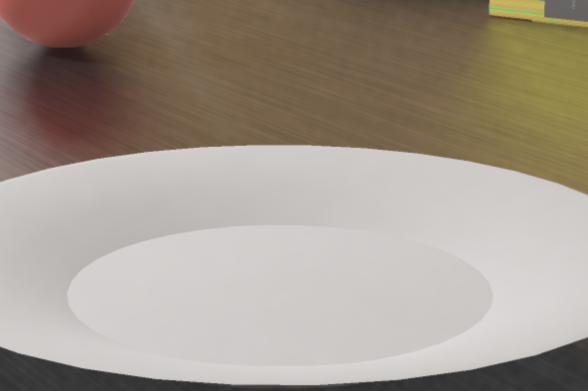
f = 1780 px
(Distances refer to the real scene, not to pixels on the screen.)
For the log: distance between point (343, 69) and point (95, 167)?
roughly 0.223 m
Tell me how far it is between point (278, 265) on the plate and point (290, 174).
roughly 0.06 m
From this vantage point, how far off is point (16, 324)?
roughly 0.406 m
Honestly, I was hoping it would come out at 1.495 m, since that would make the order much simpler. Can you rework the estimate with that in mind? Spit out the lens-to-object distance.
roughly 0.406 m
